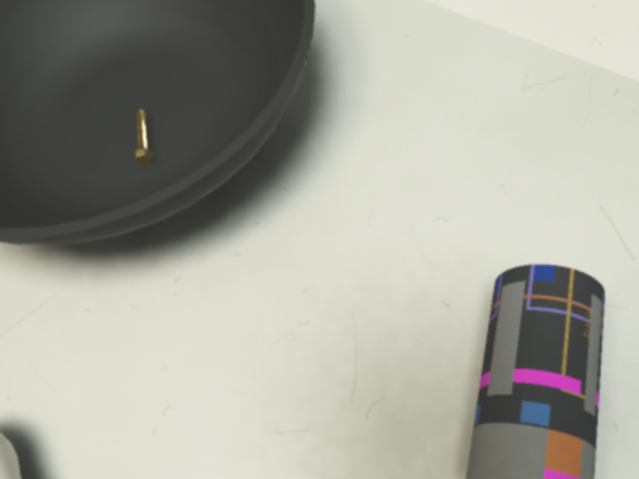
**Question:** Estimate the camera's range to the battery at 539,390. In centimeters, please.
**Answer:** 12 cm

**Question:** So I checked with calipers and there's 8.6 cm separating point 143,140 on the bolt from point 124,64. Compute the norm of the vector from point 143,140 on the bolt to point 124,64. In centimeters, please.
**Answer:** 8.6 cm

